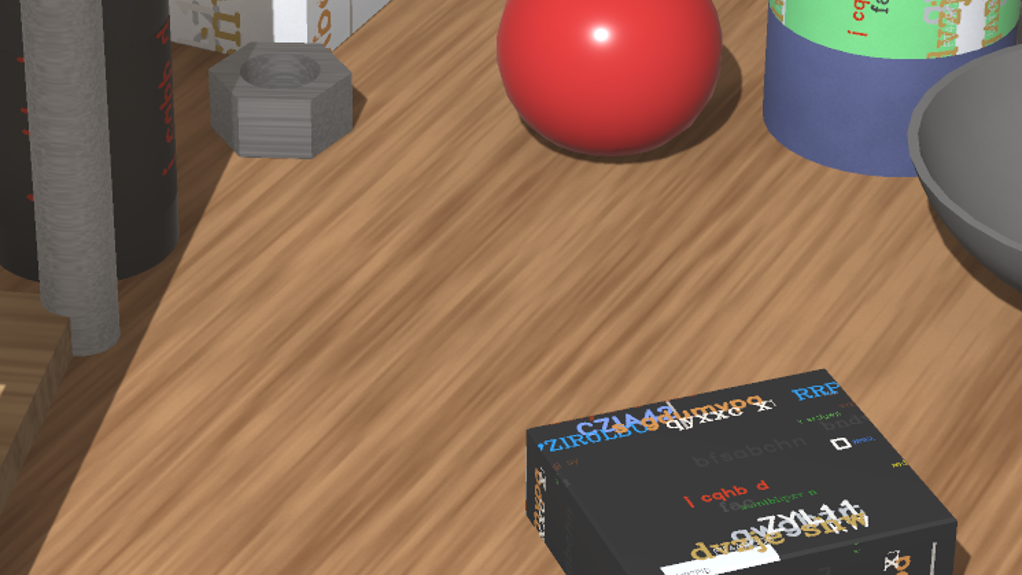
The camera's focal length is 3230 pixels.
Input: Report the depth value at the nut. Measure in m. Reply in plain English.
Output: It's about 0.978 m away.
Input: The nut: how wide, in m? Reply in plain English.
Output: I'd put it at 0.044 m.
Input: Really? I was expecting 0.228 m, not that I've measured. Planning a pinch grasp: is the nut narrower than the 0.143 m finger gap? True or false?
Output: true
